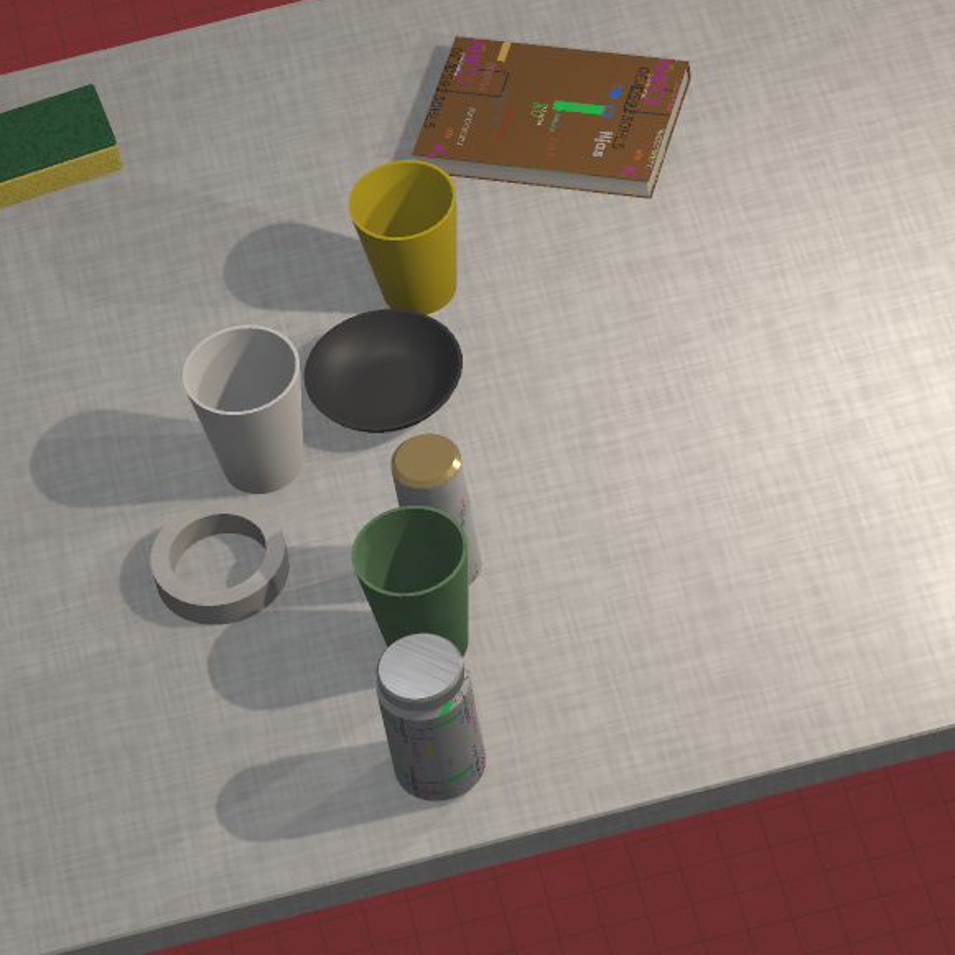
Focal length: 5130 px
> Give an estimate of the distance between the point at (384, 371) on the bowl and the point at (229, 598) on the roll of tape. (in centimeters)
26 centimetres
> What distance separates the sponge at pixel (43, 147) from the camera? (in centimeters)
425 centimetres
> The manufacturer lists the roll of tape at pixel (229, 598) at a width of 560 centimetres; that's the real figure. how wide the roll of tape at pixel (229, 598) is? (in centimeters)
About 10 centimetres, going by the photo. Is 560 centimetres a typo?
